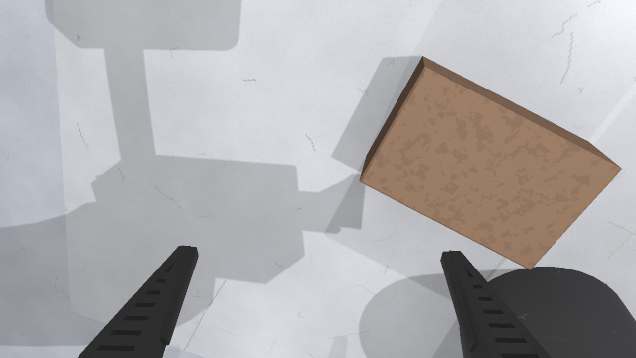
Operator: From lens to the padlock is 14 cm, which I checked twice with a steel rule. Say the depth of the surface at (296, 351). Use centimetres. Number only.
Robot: 24
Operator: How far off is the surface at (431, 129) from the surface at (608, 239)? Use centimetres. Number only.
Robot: 10
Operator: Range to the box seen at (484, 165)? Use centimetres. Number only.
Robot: 14
